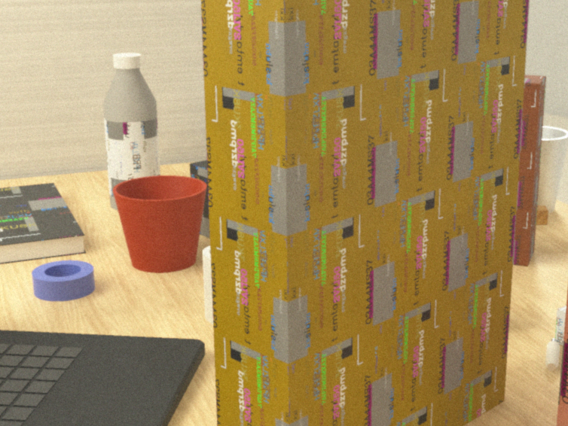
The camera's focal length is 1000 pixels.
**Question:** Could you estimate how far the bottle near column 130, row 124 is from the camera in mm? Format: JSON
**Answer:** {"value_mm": 1113}

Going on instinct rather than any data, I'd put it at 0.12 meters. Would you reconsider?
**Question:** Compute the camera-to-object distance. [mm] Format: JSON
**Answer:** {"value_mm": 1113}

